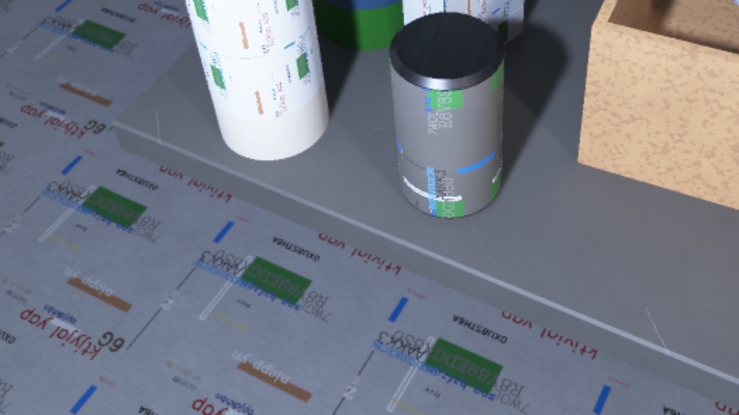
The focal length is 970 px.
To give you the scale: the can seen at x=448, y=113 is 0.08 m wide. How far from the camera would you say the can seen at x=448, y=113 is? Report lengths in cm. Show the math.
Physical span = 8.0 cm (from the question)
Endpoints: (394, 114), (501, 114)
Span in pixels = 501 − 394 = 107 px
Distance from the camera = focal length × physical span ÷ span in pixels = 970 × 8.0 ÷ 107 = 72.5 cm
